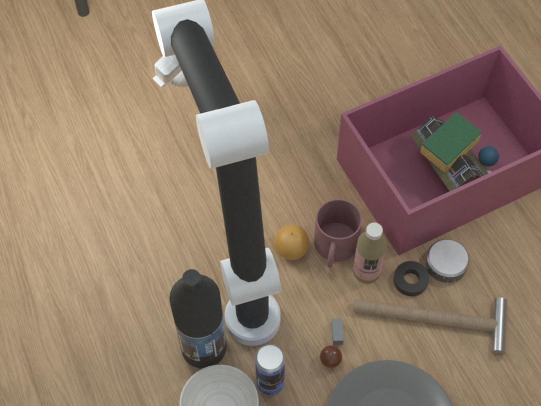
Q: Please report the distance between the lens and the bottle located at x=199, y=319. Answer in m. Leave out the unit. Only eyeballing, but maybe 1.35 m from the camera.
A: 1.62
